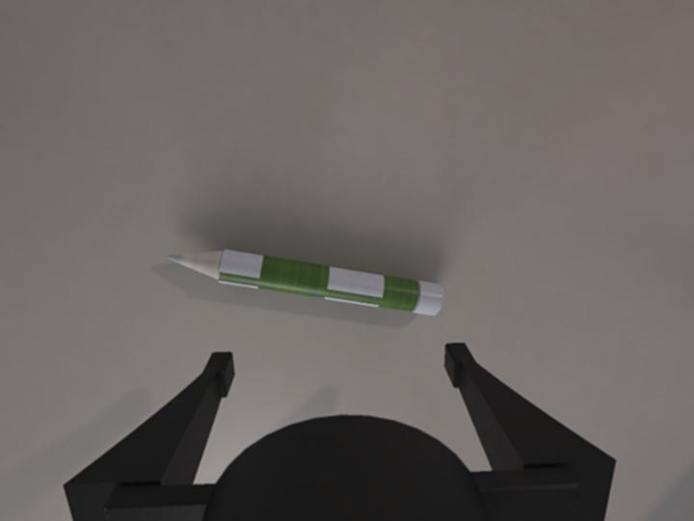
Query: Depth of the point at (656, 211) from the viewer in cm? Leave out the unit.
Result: 20.4
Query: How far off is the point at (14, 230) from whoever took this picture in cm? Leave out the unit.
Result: 17.8
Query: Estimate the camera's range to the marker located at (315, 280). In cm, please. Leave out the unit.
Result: 18.4
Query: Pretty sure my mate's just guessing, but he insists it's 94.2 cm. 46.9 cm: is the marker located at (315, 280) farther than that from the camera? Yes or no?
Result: No
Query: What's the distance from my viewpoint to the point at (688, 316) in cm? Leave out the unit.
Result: 22.5
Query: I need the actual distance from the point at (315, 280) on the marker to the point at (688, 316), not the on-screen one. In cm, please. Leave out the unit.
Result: 19
